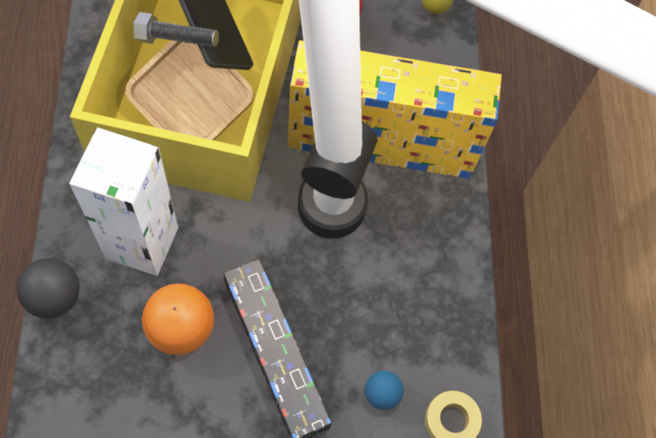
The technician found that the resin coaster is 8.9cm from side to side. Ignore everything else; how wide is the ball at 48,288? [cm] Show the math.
Depth: about 95.7 cm
Edges: (16, 288), (78, 288)
Span in the image = 78 - 16 = 62 px
Focal length: about 880 px
Actual span = depth * span in the image / focal length = 95.7 * 62 / 880 = 6.7 cm
